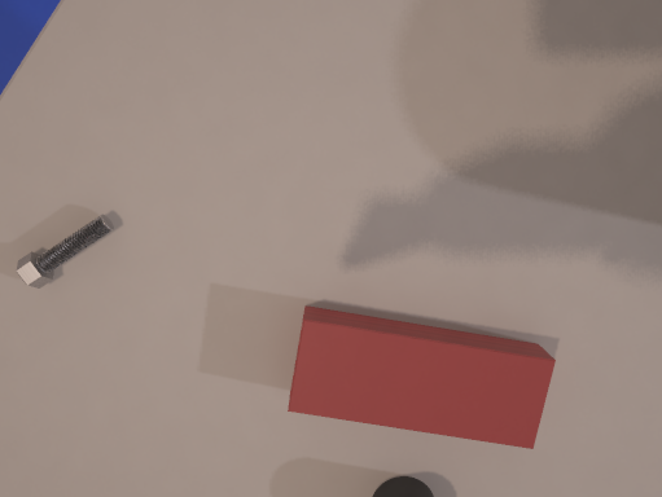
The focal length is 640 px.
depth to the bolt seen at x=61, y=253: 262 millimetres
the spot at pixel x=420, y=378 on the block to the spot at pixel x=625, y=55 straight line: 157 millimetres
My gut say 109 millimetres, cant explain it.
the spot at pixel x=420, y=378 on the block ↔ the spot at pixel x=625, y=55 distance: 157 millimetres
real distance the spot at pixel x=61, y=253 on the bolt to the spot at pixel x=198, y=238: 55 millimetres
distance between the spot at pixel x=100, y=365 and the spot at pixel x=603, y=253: 226 millimetres
